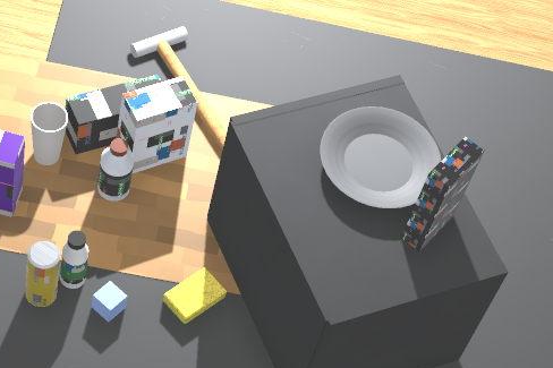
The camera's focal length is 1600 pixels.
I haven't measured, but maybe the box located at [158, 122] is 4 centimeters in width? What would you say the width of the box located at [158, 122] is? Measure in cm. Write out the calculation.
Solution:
Depth ≈ 280.0 cm
Edges: (117, 137), (195, 112)
Apparent size = √((195 − 117)² + (137 − 112)²) = 82 px
Real size = depth × apparent size ÷ focal length = 280.0 × 82 ÷ 1600 = 14.3 cm
